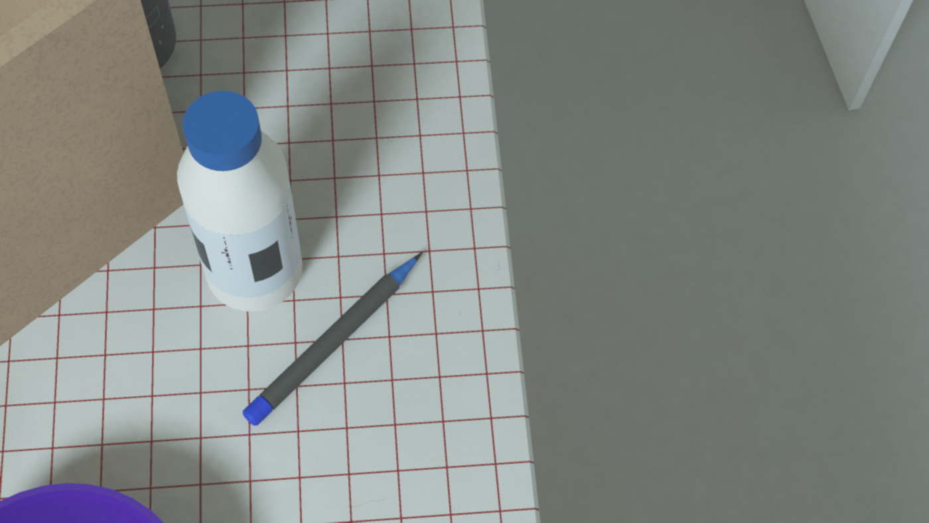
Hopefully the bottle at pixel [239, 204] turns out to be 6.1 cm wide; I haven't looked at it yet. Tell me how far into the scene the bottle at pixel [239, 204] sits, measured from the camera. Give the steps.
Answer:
Real size ≈ 4.4 cm
Edges: (187, 213), (290, 187)
Apparent size = √((290 - 187)² + (213 - 187)²) = 106 px
Focal length ≈ 1440 px
Depth = focal length × real size / apparent size = 1440 × 4.4 / 106 = 59.8 cm
